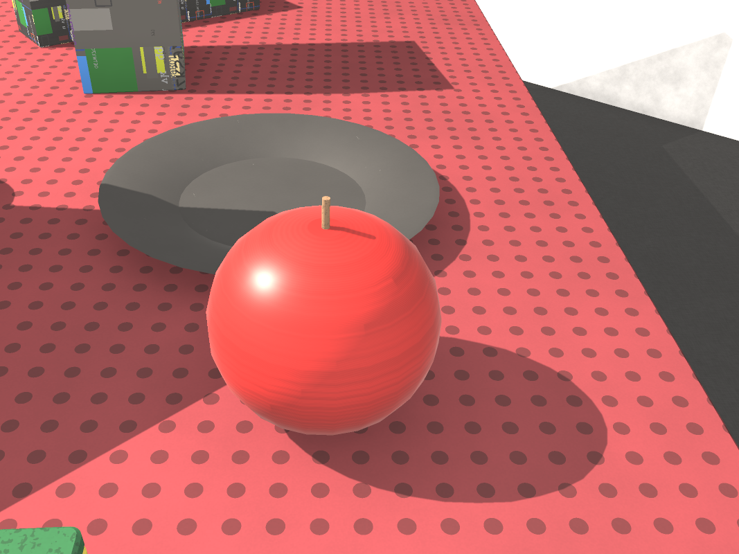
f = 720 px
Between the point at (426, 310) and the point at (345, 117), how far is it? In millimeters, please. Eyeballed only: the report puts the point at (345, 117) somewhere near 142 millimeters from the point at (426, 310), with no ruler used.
271 millimeters
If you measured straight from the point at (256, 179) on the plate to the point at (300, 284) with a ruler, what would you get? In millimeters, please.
190 millimeters
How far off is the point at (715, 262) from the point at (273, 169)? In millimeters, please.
1451 millimeters
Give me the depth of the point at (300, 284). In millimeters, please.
204 millimeters
